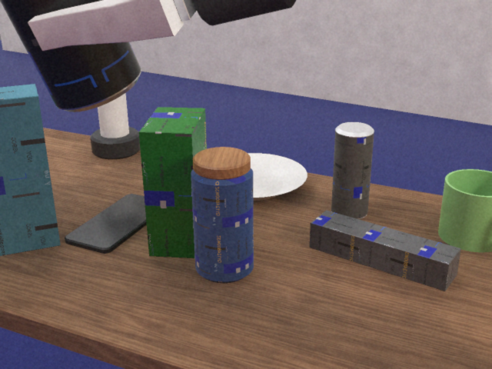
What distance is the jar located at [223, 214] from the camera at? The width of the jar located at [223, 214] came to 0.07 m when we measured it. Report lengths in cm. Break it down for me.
True size = 7.0 cm (as stated)
Endpoints: (193, 216), (253, 213)
Size in pixels = √((253 − 193)² + (216 − 213)²) = 60 px
Focal length ≈ 640 px
Distance = focal length × true size / size in pixels = 640 × 7.0 / 60 = 74.7 cm
